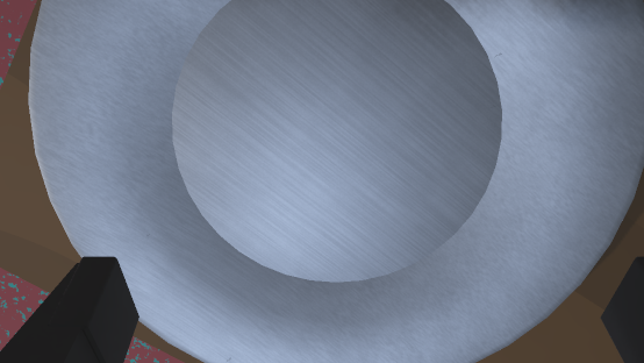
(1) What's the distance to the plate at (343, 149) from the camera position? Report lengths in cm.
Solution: 21.5 centimetres
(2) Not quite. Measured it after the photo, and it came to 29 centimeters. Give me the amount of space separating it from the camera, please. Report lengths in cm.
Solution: 29 centimetres
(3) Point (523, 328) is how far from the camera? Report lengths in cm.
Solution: 30.6 centimetres
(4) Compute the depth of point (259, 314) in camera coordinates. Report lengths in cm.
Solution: 32.2 centimetres
